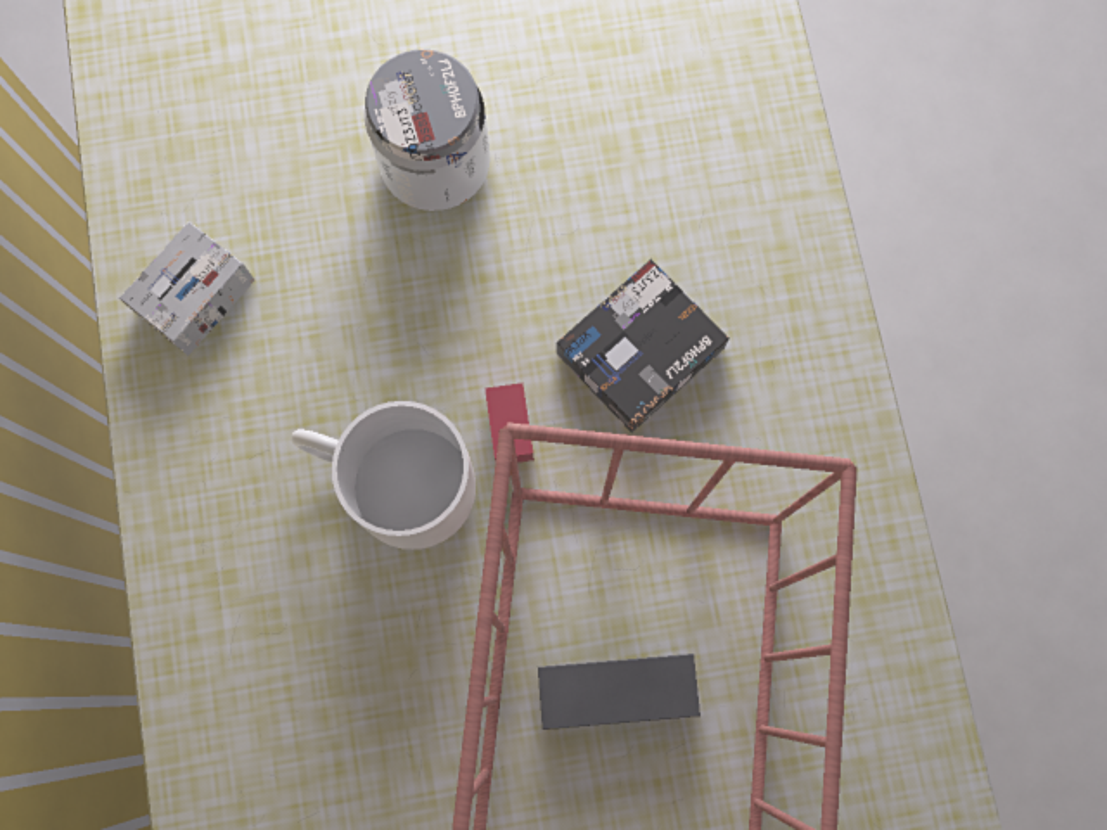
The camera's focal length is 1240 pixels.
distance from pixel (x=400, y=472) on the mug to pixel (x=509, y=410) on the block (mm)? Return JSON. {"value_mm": 86}
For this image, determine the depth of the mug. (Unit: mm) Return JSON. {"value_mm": 836}
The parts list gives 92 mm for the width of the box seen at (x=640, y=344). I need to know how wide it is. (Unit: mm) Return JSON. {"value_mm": 92}
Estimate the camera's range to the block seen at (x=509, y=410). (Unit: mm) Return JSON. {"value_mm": 819}
